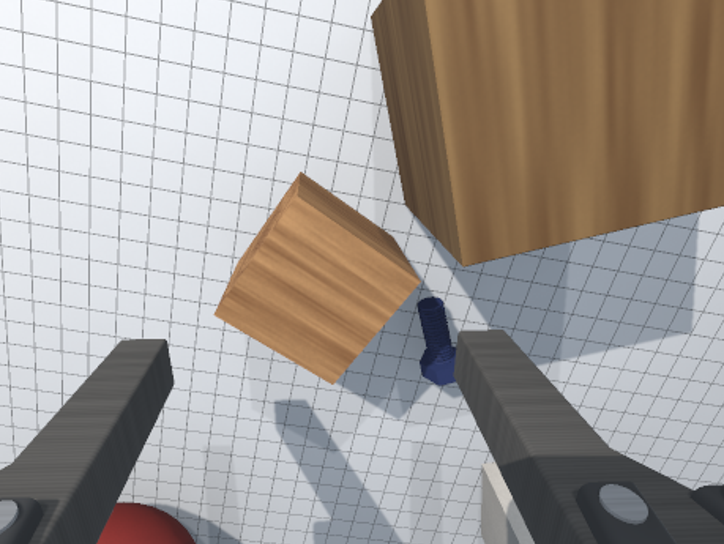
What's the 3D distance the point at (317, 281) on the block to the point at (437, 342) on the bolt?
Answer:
Around 5.3 cm, point to point.
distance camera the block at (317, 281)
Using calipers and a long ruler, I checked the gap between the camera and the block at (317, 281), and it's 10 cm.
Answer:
The stated value is 10 cm.
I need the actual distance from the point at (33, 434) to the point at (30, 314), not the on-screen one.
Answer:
I get 5.1 cm.
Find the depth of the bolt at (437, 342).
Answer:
The depth is 14.1 cm.
